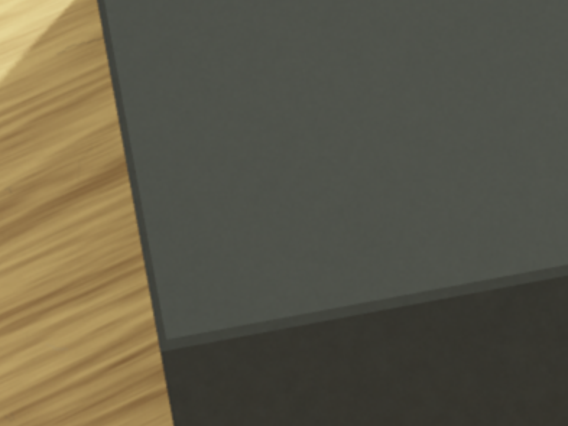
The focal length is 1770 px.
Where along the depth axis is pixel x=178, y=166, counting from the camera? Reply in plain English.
In camera coordinates, pixel x=178, y=166 has a depth of 18 centimeters.
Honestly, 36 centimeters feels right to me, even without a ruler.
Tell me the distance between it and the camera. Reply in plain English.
The distance between the lens and pixel x=178, y=166 is 18 centimeters.
